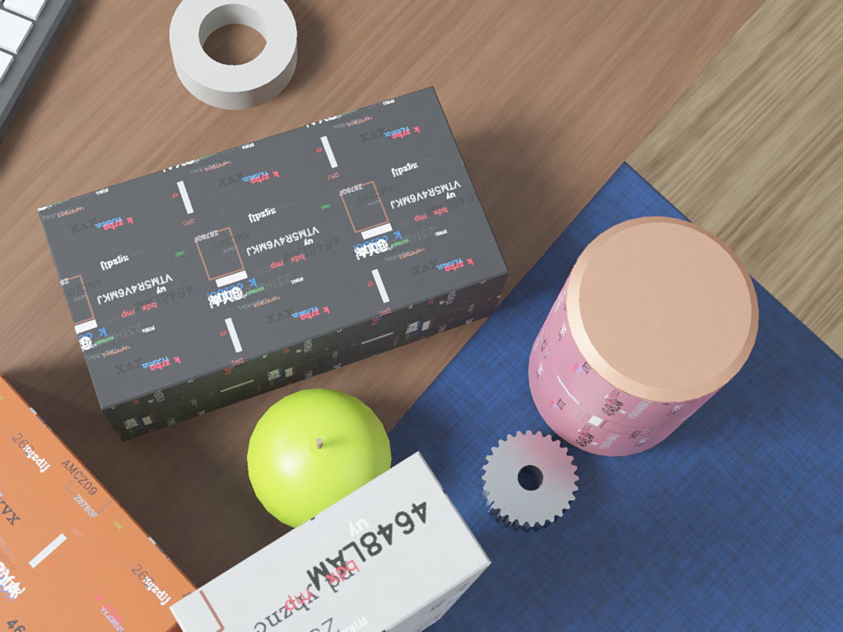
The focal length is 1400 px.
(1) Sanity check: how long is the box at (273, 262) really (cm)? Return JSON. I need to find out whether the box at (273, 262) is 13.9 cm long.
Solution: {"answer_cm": 17.3}
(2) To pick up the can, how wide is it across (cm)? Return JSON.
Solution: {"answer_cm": 7}
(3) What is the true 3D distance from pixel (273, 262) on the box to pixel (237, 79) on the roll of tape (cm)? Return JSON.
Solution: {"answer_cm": 11.3}
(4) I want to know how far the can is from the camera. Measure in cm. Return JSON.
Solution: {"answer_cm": 52.5}
